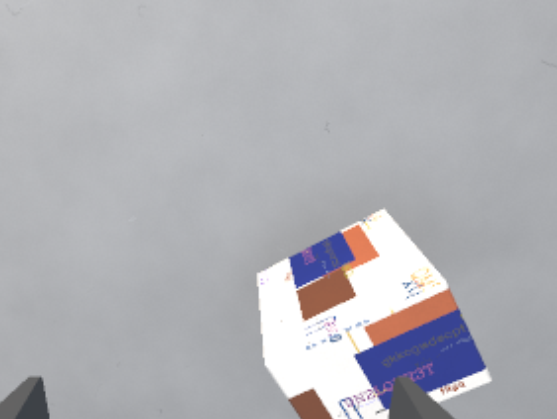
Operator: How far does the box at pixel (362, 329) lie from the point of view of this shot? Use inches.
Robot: Approximately 6.1 inches.
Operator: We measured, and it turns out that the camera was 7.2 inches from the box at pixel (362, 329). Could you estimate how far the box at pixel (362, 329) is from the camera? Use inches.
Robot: 7.2 inches.
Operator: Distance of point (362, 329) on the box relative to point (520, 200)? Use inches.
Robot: Approximately 5 inches.
